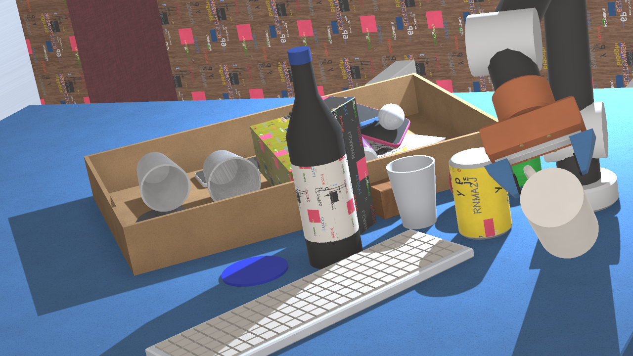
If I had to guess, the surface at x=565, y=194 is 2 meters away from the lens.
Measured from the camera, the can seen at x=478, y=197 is 1.9 meters away.
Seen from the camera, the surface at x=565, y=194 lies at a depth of 1.6 meters.
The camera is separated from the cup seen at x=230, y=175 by 2.3 meters.
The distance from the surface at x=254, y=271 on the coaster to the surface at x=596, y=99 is 0.8 meters.
